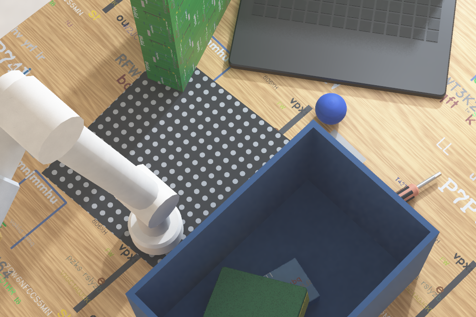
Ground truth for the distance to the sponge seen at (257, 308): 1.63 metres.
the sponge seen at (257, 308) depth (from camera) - 1.63 metres
